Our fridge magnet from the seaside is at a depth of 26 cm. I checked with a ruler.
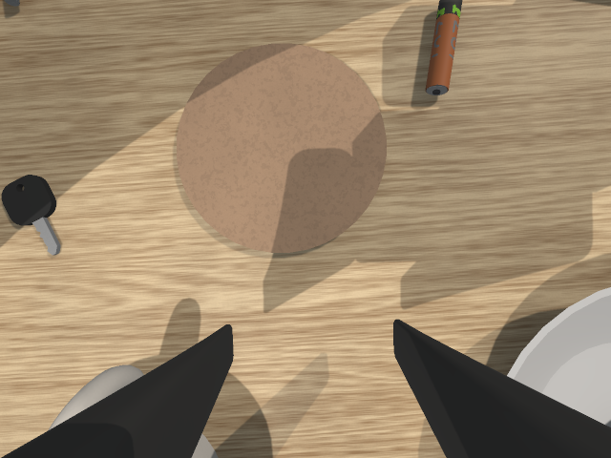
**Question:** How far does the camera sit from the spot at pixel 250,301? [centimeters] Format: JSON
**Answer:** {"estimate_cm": 16}

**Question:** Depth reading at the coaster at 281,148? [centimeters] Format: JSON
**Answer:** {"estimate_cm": 15}

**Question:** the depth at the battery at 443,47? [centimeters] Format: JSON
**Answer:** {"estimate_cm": 15}

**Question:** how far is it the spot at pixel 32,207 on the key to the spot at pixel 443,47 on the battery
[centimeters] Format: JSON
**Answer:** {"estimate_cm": 21}

